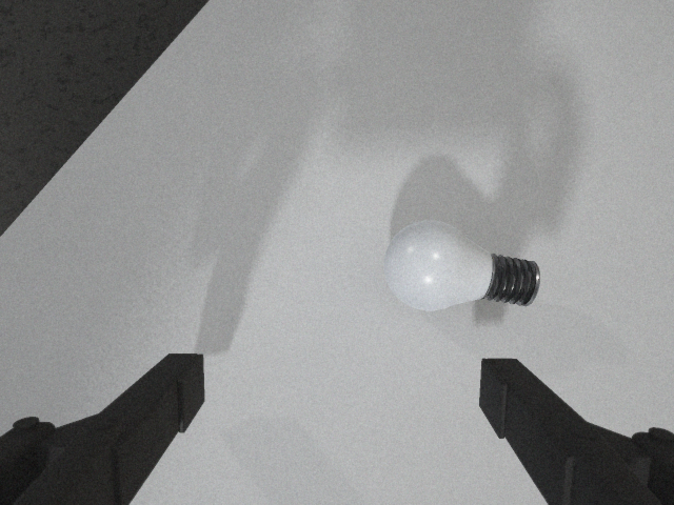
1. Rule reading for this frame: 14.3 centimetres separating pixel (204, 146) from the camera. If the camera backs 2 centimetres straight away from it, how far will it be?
16.3 centimetres
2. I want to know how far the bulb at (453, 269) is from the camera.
10.9 centimetres
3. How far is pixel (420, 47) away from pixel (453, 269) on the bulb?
9.8 centimetres
